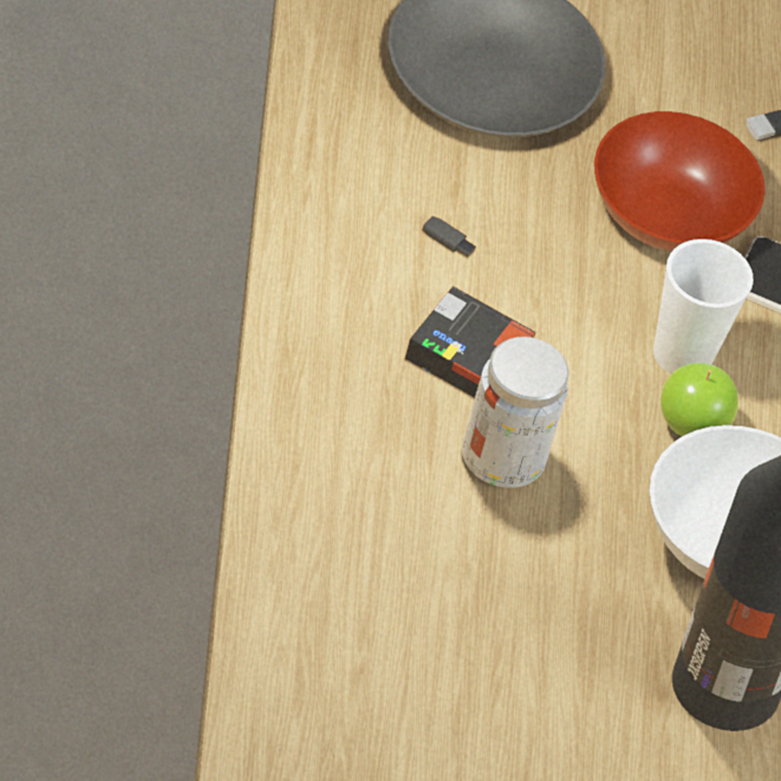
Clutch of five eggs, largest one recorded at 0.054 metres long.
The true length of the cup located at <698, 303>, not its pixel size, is 0.1 metres.
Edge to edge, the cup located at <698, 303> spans 0.06 metres.
